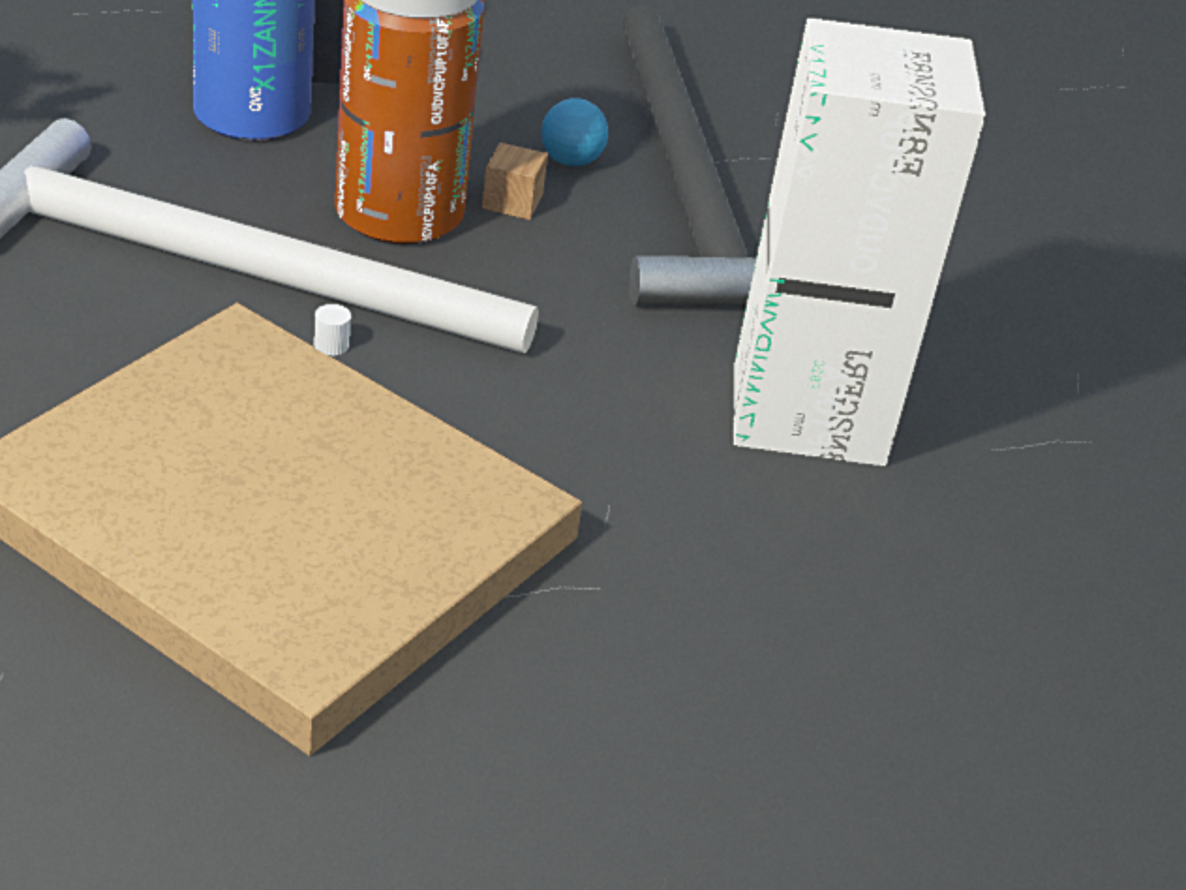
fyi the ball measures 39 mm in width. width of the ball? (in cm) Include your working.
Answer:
Physical size ~ 3.9 cm (given)
There's nothing to calculate: the width is 3.9 cm.
